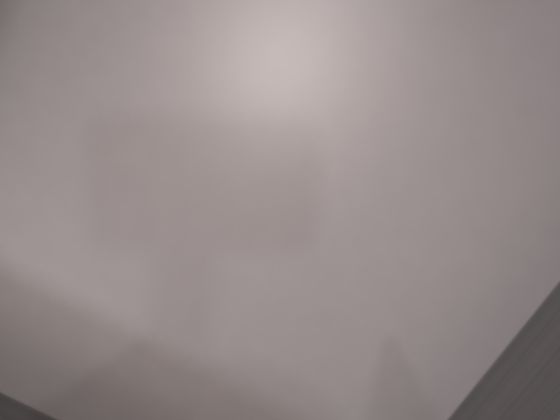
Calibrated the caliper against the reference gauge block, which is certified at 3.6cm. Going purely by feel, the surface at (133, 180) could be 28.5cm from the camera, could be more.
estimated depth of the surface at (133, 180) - 21.3cm
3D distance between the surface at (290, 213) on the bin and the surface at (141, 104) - 6.6cm
